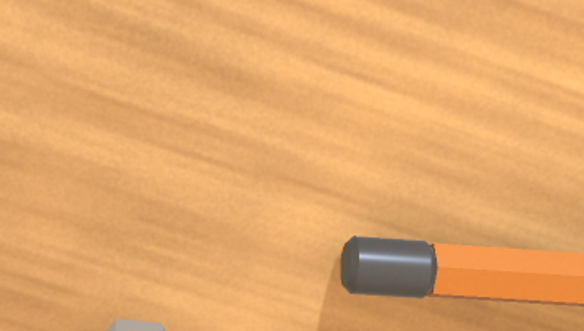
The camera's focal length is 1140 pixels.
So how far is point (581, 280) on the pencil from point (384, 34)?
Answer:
roughly 48 mm
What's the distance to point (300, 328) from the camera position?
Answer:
roughly 185 mm
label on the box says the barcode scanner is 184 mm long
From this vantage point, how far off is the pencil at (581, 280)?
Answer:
roughly 179 mm
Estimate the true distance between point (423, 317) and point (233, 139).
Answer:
roughly 44 mm
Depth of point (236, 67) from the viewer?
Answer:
roughly 170 mm
